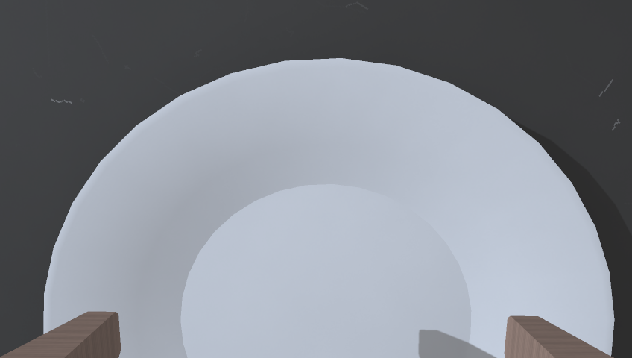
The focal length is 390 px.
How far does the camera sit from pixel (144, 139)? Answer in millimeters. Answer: About 140mm.
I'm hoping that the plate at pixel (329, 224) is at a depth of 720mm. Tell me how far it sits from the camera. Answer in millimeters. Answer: About 162mm.
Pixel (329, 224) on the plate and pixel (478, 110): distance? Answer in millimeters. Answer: About 72mm.
